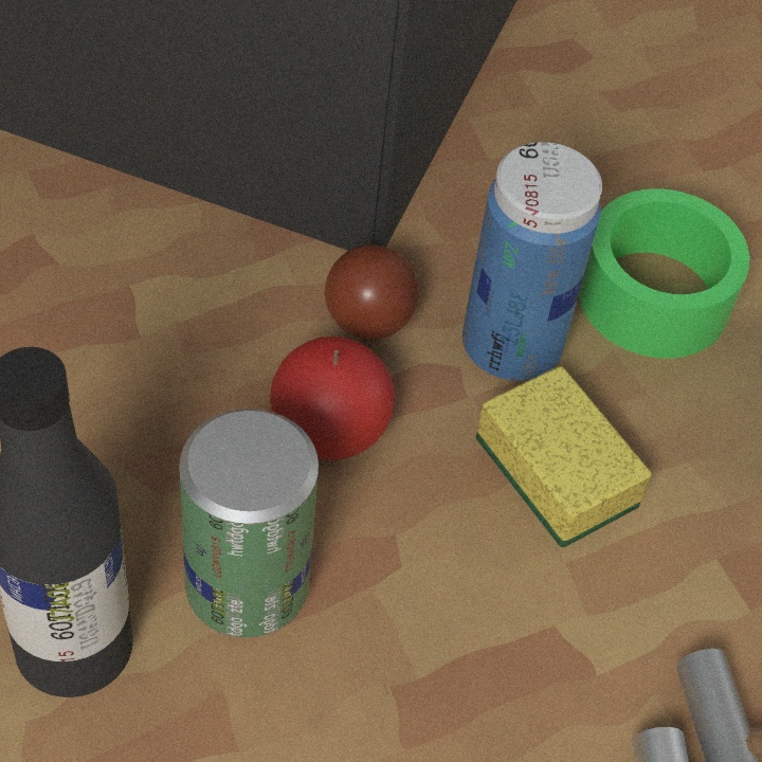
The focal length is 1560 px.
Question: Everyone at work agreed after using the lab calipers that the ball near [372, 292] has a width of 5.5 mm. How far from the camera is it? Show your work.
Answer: 5.5 mm can't be right, so I'll go by the picture.
Physical size: about 5.5 cm
Endpoints: (338, 259), (404, 324)
Apparent size = sqrt((404 - 338)^2 + (324 - 259)^2) = 93 px
Depth = focal length * physical size / apparent size = 1560 * 5.5 / 93 = 92.3 cm
